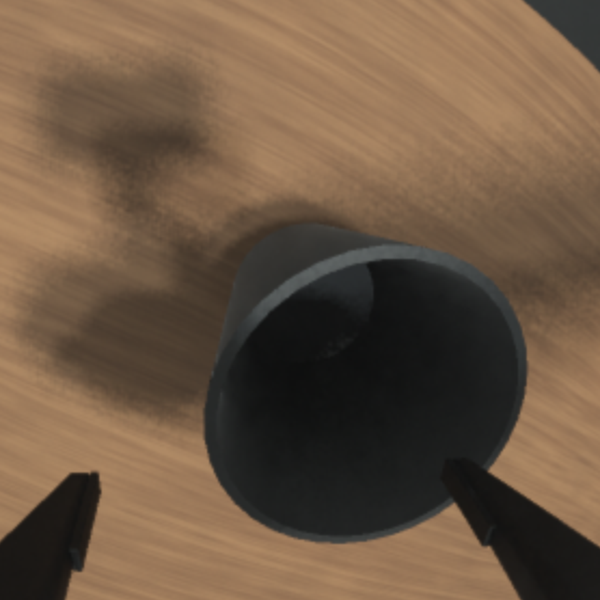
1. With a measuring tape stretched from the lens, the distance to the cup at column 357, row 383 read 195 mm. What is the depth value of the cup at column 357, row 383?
That's 195 mm.
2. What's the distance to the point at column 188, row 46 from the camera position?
The camera is 168 mm from the point at column 188, row 46.
